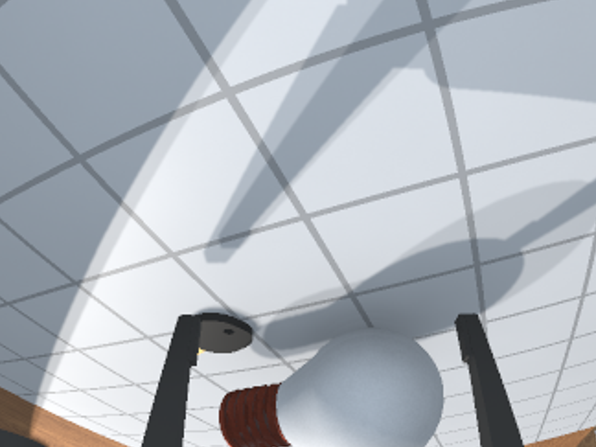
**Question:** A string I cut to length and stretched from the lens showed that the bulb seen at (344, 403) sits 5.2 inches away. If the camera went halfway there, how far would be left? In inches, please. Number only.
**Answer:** 2.6

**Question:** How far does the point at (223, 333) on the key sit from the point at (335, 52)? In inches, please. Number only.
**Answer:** 4.4

